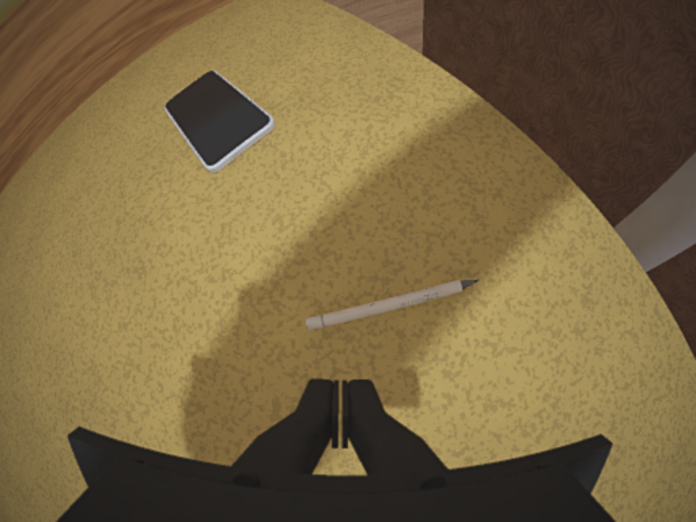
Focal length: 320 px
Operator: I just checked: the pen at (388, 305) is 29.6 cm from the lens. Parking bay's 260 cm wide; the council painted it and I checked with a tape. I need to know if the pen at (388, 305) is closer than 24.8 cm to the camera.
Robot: no
